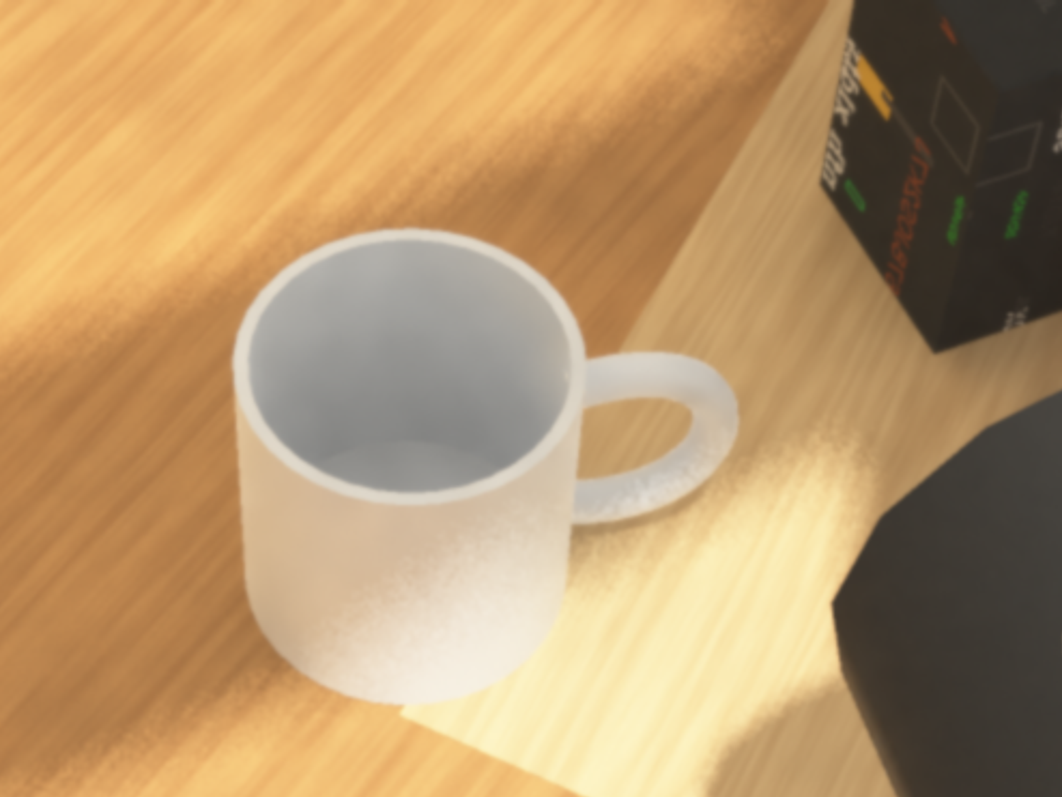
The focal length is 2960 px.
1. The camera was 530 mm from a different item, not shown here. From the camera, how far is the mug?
691 mm from the camera.
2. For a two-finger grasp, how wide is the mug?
101 mm wide.
